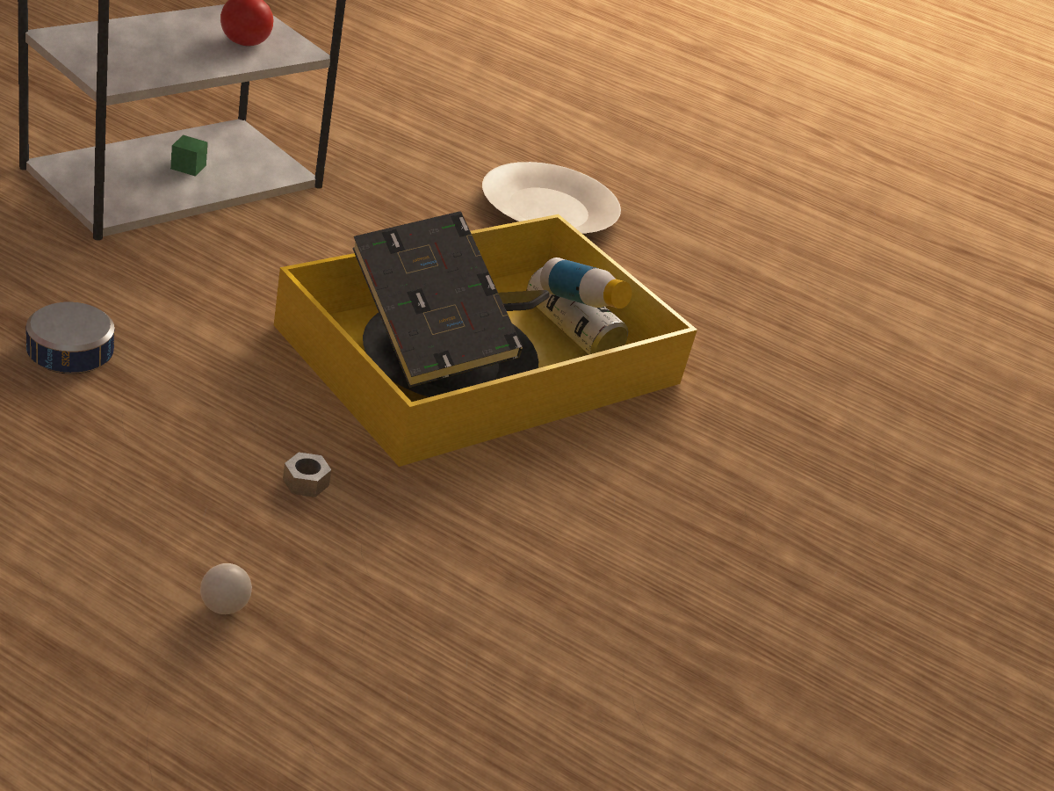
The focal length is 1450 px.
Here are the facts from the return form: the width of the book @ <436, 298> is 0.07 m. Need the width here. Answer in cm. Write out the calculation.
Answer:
Real span = 7.0 cm (your figure)
Answer: 7.0 cm
